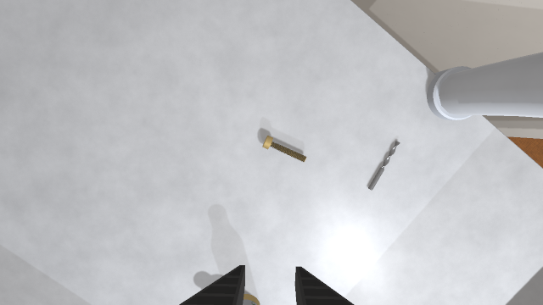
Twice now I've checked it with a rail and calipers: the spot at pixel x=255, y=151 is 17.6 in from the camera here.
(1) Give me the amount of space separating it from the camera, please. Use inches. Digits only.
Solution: 17.6
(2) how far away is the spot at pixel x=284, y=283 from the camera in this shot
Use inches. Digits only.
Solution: 18.9
